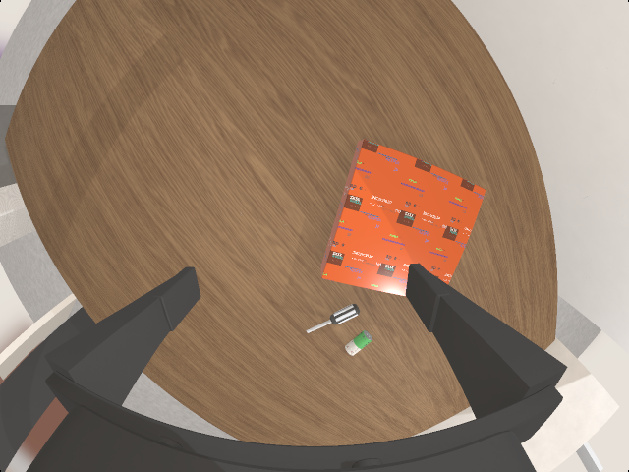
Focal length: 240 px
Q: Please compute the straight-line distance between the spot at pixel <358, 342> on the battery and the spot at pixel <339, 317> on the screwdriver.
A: 73 millimeters
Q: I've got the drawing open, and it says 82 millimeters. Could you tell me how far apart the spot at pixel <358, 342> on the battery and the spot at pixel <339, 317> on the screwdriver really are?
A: 82 millimeters
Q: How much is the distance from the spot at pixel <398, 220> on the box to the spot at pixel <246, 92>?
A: 328 millimeters
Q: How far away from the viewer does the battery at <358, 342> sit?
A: 475 millimeters
